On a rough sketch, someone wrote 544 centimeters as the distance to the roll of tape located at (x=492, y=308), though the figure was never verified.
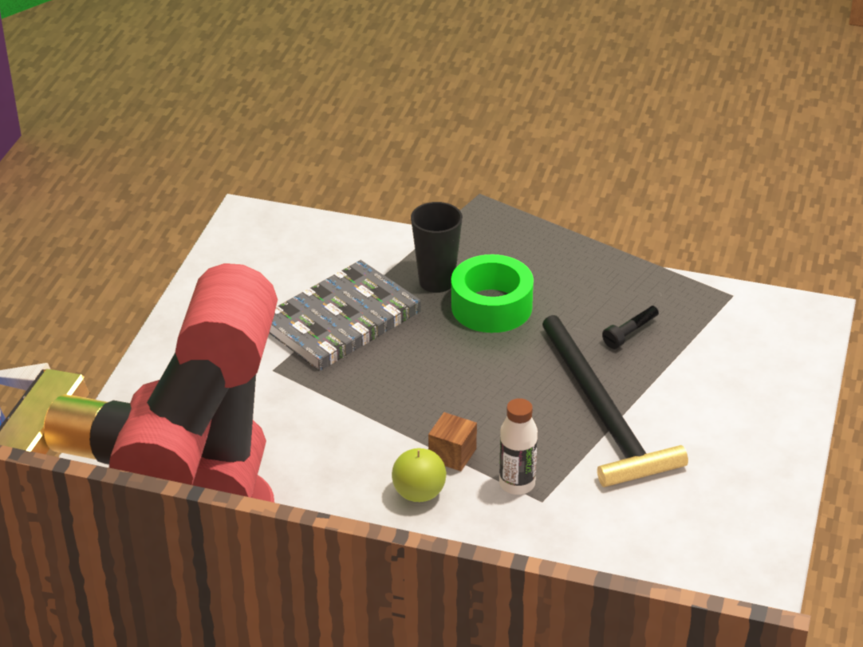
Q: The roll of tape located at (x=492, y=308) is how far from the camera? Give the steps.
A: Physical size ≈ 10.8 cm
Edge pixels: (451, 293), (532, 293)
Size in the image = 532 − 451 = 81 px
Focal length ≈ 1850 px
Depth = focal length × physical size / size in the image = 1850 × 10.8 / 81 = 246.7 cm
